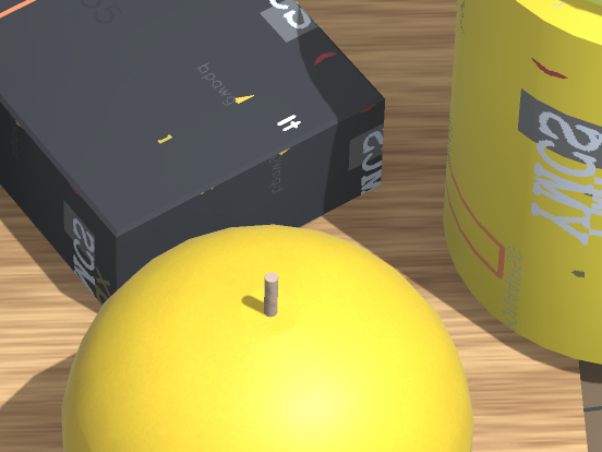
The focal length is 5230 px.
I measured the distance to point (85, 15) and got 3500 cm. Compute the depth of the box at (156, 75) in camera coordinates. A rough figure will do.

About 106 cm.

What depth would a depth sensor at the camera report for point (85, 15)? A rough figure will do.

That 3500 cm doesn't fit this picture. I'd estimate 107 cm.

